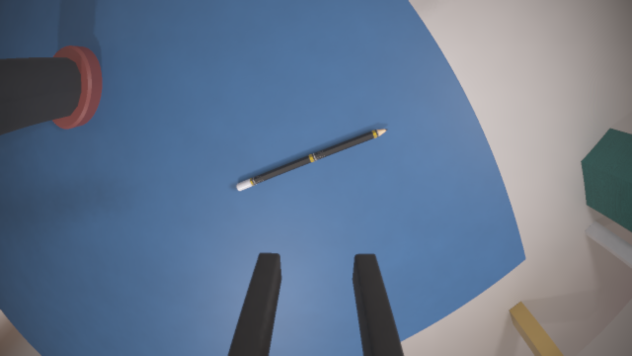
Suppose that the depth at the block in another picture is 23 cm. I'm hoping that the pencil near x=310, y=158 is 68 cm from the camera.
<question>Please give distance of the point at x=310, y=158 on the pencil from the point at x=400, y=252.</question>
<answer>About 14 cm.</answer>
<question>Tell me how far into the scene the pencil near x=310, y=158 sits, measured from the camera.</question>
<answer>The camera is 23.9 cm from the pencil near x=310, y=158.</answer>
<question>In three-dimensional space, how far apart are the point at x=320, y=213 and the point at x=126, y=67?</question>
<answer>Somewhere around 24 cm.</answer>
